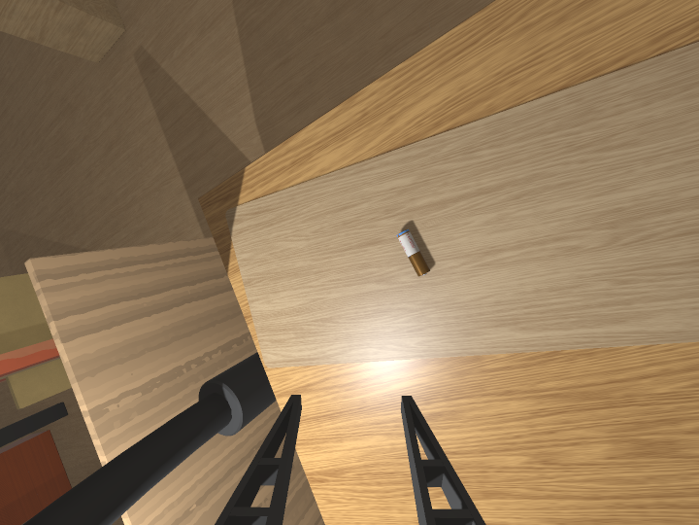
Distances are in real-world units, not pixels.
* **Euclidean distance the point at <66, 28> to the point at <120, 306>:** 55 inches
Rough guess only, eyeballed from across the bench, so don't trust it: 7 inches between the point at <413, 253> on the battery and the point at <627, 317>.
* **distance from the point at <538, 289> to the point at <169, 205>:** 60 inches
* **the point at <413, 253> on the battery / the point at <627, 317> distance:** 8 inches
